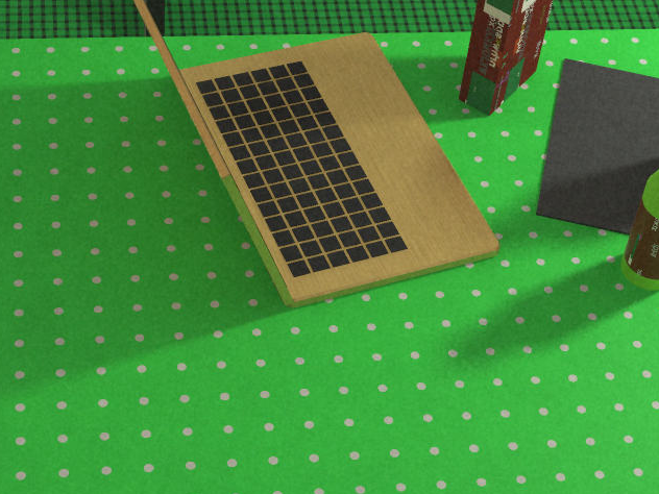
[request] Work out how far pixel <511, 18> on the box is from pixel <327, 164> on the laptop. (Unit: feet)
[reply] 0.7 ft.
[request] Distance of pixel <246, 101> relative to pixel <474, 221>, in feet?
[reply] 0.8 ft.
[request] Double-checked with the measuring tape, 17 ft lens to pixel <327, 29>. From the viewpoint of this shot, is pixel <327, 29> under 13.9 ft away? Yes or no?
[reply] No.
